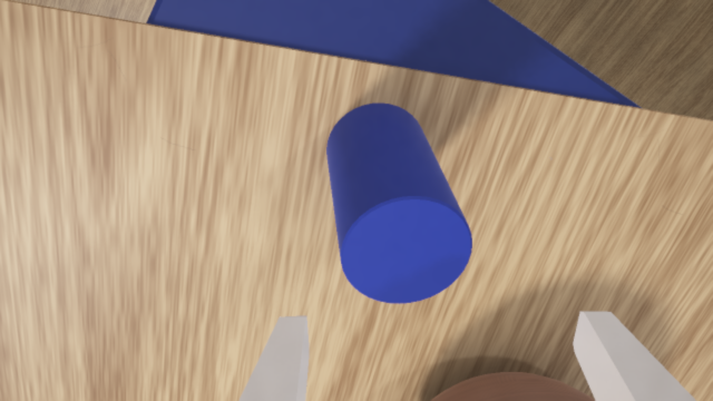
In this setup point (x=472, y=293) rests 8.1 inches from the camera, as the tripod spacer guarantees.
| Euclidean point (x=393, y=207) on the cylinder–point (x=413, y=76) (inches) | 2.2 |
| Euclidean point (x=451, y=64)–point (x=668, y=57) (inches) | 28.7 |
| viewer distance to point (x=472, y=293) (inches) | 8.1 |
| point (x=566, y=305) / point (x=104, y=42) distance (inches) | 7 |
